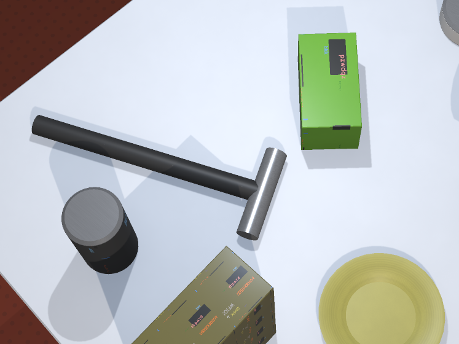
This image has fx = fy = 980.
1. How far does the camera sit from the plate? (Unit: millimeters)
around 1119 mm
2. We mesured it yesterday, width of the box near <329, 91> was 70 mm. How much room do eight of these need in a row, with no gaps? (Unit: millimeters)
560 mm
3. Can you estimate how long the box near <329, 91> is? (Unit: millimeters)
around 139 mm
